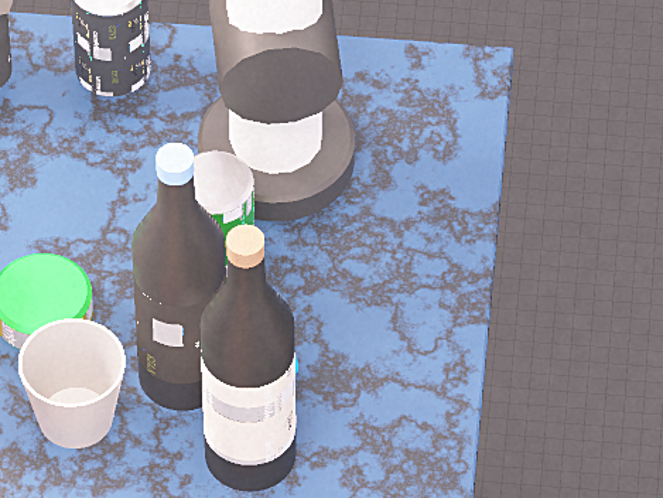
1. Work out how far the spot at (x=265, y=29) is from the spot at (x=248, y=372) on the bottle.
0.31 m
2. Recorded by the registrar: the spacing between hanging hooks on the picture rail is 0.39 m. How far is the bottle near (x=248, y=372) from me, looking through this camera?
4.3 m
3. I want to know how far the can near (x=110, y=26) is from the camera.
4.6 m
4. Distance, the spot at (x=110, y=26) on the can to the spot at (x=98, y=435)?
0.37 m
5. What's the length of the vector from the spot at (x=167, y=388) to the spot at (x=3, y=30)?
0.38 m
